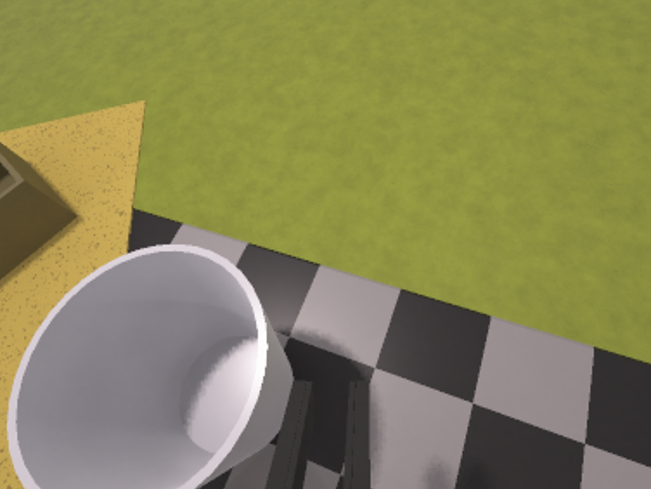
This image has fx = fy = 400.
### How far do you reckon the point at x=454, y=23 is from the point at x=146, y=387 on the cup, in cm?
about 156.5 centimeters

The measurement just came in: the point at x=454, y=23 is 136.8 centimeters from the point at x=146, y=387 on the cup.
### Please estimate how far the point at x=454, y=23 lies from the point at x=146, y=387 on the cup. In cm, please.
136.8 centimeters

